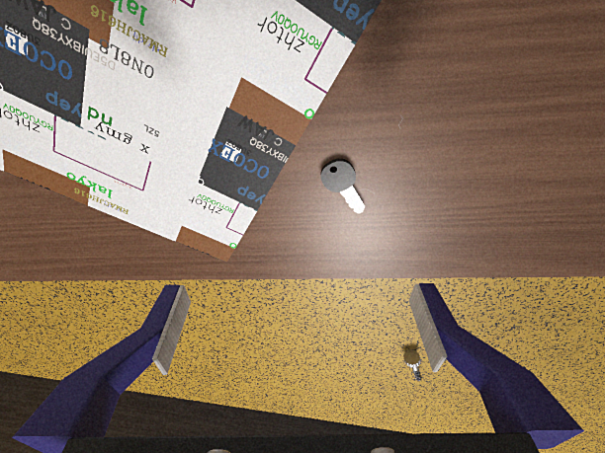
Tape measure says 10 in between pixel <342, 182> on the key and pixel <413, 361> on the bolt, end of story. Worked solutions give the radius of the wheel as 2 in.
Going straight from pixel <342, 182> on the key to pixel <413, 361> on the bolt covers 10 in.
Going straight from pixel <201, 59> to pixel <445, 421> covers 24 in.
